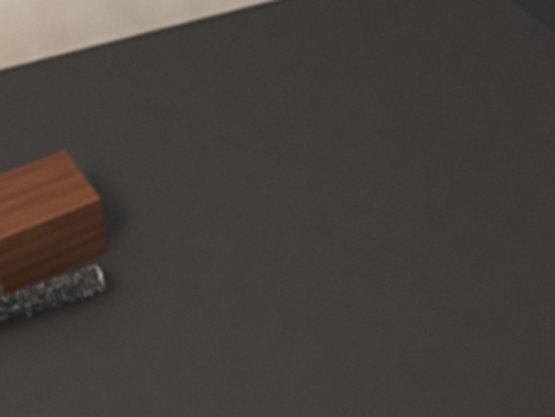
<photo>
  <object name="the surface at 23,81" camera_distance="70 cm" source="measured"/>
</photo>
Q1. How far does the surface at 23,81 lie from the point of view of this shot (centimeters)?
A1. 70 cm

